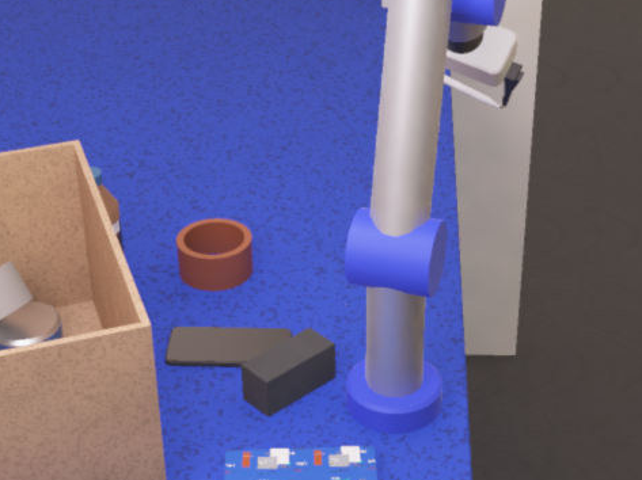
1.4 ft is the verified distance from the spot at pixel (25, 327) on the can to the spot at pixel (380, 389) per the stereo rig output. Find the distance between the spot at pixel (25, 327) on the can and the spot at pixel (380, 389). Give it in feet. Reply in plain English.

1.4 ft

